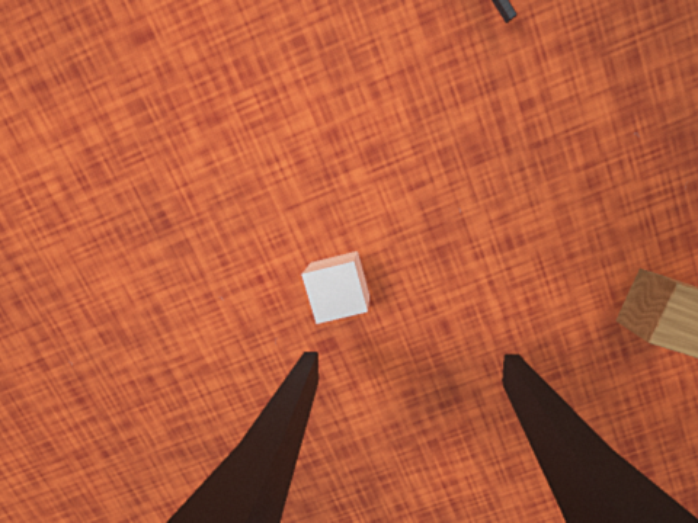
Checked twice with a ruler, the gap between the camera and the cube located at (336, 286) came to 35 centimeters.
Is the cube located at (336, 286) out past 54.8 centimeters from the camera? No.
